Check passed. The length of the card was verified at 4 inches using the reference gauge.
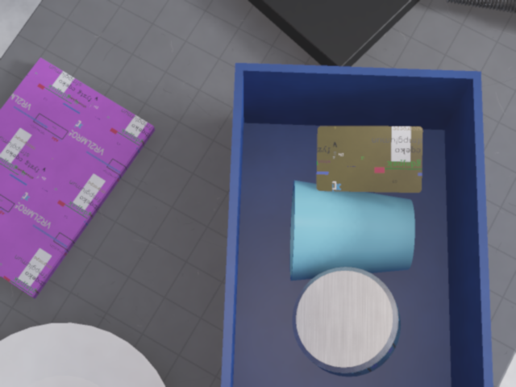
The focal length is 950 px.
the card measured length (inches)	4
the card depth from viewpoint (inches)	36.4
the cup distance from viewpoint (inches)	36.1
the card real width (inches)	2.5
